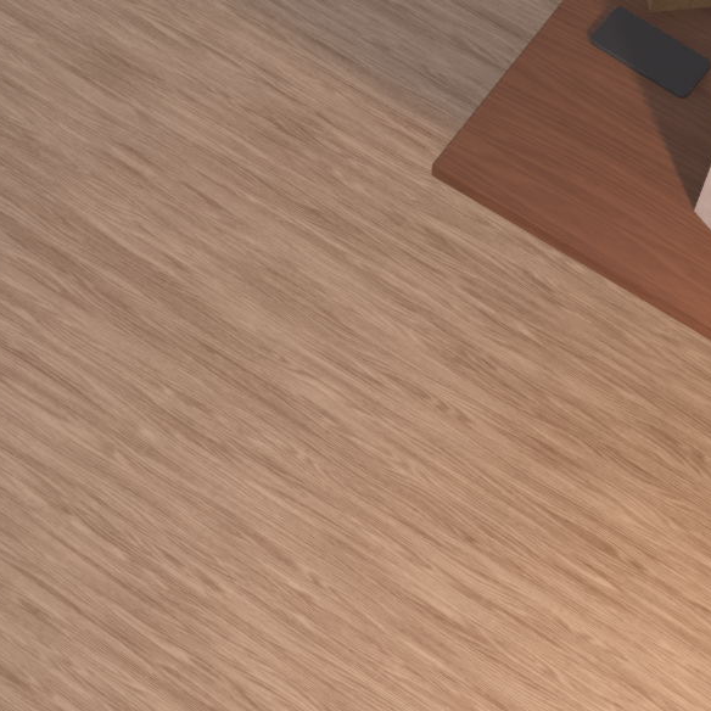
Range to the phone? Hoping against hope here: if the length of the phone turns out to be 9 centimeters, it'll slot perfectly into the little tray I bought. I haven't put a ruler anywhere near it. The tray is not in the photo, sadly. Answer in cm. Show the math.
Physical span: about 15.5 cm
Endpoints: (603, 23), (699, 81)
Apparent span = sqrt((699 - 603)^2 + (81 - 23)^2) = 112 px
Focal length: about 1510 px
Depth = focal length * physical span / apparent span = 1510 * 15.5 / 112 = 209.0 cm
